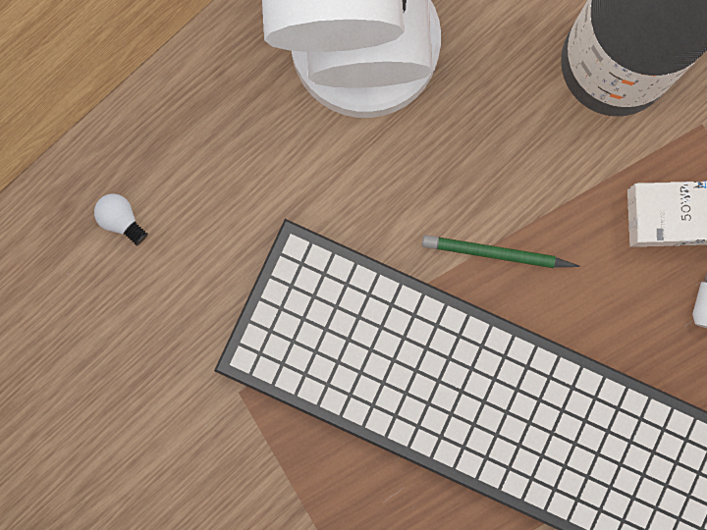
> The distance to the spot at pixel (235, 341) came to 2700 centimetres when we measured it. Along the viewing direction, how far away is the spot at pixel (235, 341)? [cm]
About 123.5 centimetres, going by the photo. Is 2700 centimetres a typo?
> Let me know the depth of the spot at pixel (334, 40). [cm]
103.5 centimetres
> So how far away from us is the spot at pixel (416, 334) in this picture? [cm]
123.3 centimetres
